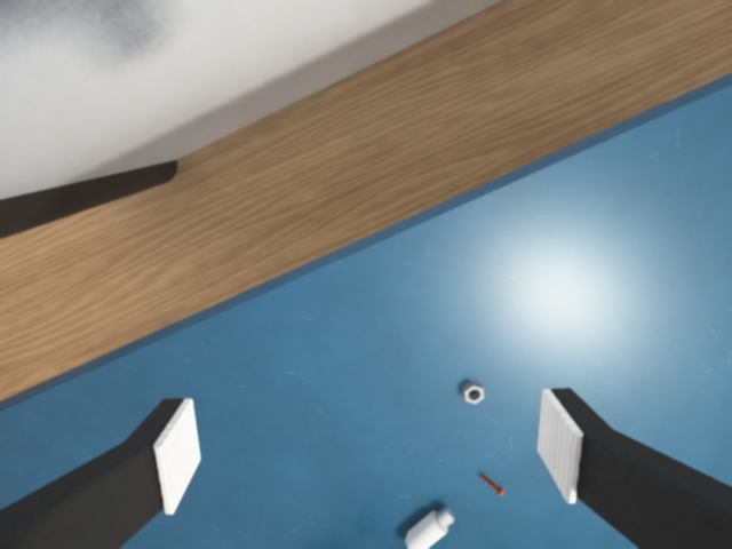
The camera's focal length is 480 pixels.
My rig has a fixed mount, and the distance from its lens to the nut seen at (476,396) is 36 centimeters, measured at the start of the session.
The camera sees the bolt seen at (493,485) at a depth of 39 centimeters.
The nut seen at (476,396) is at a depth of 36 centimeters.
